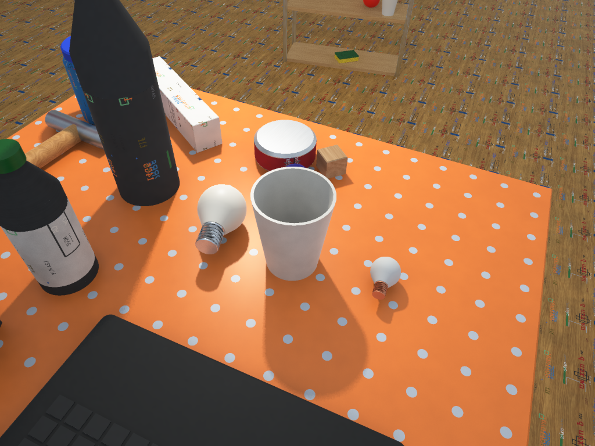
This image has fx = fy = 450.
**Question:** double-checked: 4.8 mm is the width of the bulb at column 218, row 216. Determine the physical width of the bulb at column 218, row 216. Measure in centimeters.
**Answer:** About 4.8 cm, going by the photo. Is 4.8 mm a typo?

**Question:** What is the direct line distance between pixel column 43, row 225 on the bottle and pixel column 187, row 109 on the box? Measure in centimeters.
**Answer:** 28.7 cm

